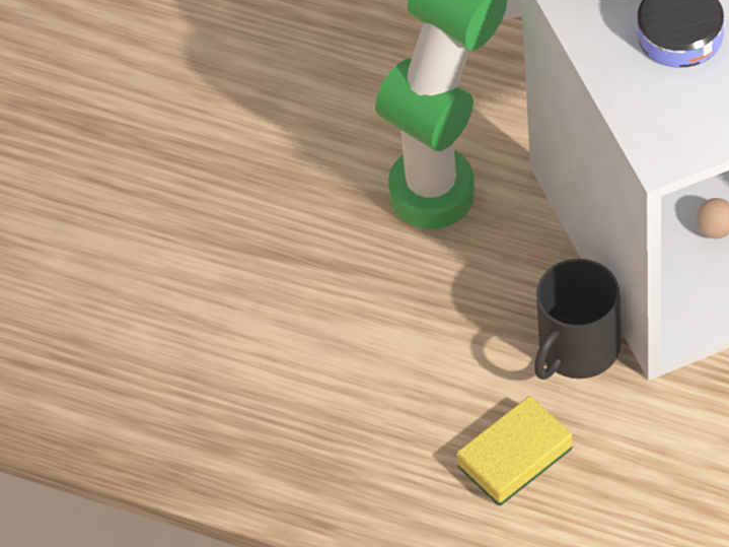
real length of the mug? 0.12 m
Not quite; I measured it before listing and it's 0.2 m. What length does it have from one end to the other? 0.2 m
